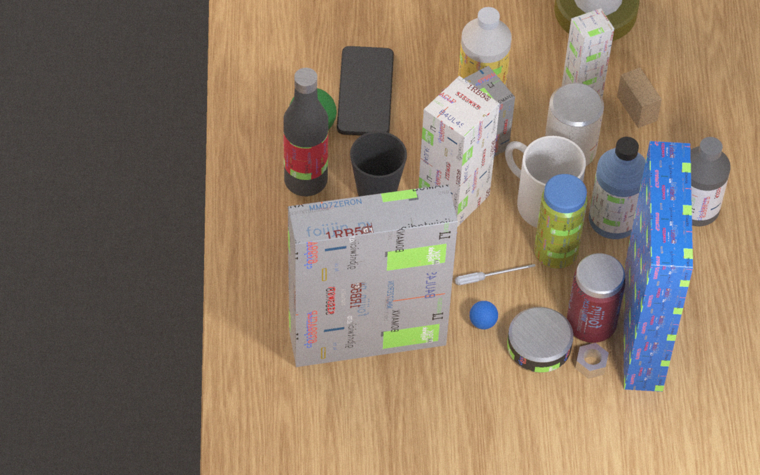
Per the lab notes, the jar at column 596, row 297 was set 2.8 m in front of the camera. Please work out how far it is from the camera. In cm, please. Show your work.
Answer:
Depth ≈ 280.0 cm (from the question)
Answer: 280.0 cm
